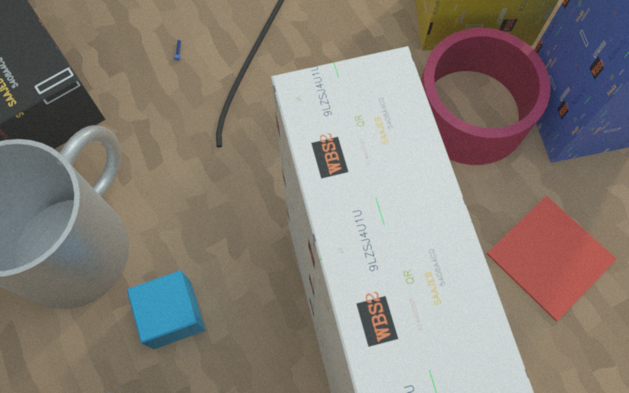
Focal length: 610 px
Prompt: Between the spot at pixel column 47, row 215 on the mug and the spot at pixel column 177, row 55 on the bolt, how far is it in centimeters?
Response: 16.1

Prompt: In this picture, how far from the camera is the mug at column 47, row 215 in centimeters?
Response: 45

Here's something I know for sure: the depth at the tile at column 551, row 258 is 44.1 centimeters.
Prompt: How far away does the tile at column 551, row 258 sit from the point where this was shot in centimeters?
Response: 44.1

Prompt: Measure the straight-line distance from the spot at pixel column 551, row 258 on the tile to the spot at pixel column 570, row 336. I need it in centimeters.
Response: 5.6

